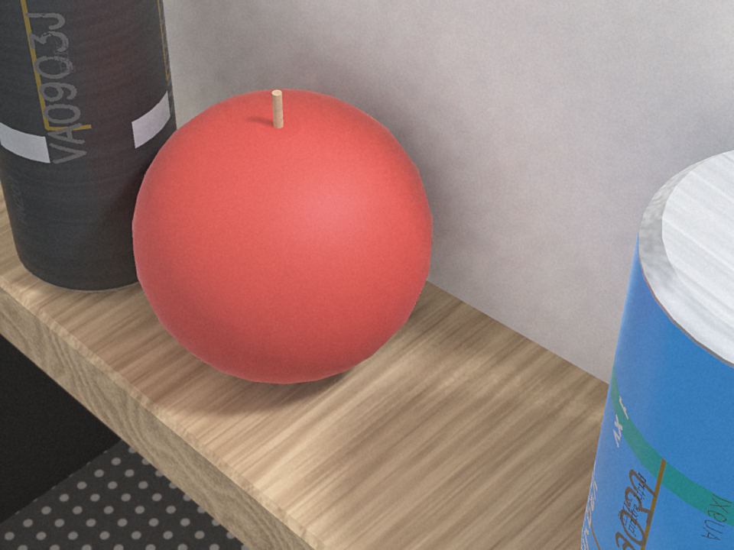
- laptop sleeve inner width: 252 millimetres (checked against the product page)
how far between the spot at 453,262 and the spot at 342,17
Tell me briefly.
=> ~79 millimetres
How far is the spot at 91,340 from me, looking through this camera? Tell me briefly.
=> It's roughly 400 millimetres from the lens.
